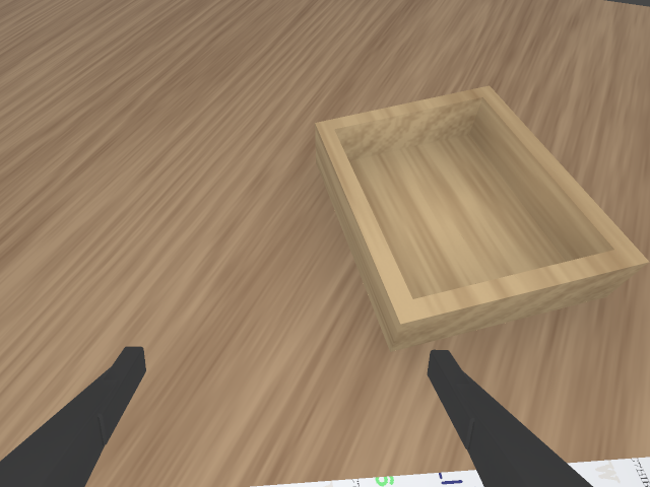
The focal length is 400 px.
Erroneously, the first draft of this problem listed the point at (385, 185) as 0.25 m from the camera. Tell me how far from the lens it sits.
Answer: 0.19 m.
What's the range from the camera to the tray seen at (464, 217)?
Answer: 0.179 m.
